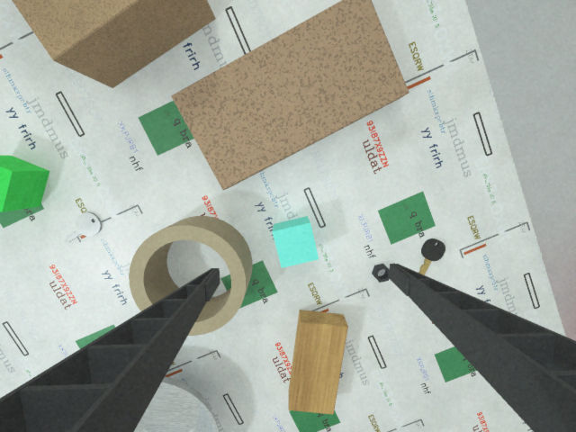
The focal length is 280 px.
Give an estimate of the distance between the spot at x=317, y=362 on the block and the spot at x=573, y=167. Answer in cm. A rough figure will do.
Around 148 cm, point to point.

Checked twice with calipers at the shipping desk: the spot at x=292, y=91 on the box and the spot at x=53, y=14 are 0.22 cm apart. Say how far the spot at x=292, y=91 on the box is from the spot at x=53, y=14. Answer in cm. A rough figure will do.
That 0.22 cm doesn't fit this picture. I'd estimate 17 cm.

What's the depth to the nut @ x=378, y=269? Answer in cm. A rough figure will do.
Approximately 28 cm.

